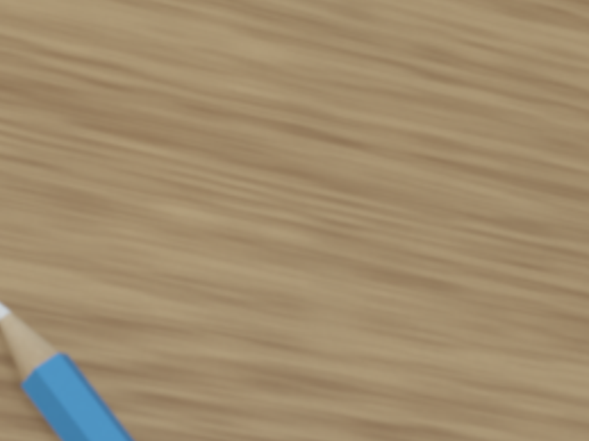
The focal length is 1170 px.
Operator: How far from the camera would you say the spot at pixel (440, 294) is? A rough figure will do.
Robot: 0.21 metres.
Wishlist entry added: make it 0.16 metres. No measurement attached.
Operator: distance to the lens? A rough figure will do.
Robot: 0.21 metres.
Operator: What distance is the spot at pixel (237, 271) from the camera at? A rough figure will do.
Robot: 0.2 metres.
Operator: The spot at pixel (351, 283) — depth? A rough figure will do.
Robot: 0.2 metres.
